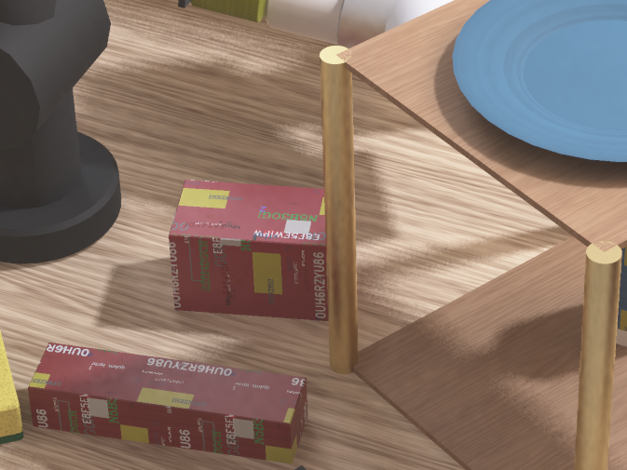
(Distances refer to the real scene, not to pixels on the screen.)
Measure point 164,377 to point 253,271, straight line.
about 0.13 meters
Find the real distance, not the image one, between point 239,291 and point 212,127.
about 0.24 meters
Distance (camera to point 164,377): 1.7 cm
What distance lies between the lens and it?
1.7 cm can't be right. It looks like about 1.73 meters.
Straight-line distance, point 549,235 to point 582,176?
about 0.4 meters
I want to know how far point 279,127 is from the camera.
about 2.02 meters
